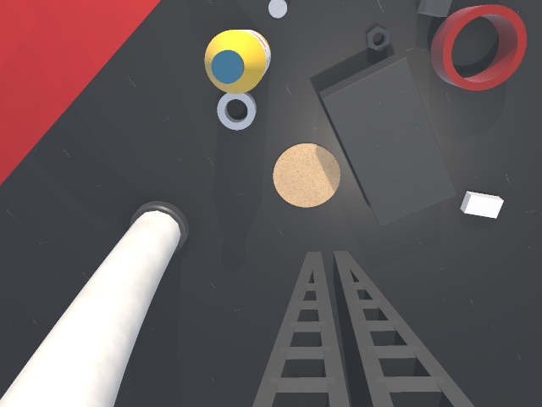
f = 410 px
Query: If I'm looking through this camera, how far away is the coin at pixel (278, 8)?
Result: 52.2 cm.
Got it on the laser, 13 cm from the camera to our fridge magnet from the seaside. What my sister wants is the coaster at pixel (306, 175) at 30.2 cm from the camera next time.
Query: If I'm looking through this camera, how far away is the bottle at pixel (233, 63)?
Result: 38.2 cm.
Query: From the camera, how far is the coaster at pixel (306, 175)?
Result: 60.6 cm.
